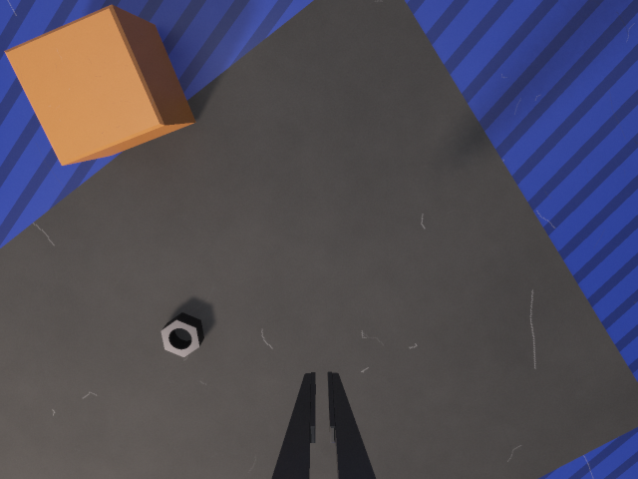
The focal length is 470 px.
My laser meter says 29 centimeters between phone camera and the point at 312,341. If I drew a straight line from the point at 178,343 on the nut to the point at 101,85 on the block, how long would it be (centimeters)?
It comes to 15.4 centimeters.
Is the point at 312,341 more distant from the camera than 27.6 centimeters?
Yes.
